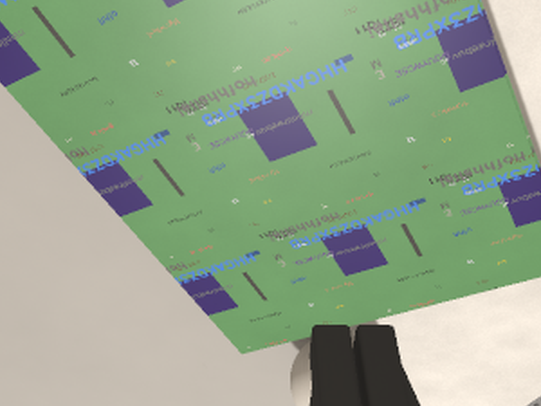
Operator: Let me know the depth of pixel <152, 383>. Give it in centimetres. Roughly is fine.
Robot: 36 cm
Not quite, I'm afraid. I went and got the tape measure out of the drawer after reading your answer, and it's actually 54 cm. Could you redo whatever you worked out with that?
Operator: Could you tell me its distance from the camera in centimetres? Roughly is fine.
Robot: 54 cm
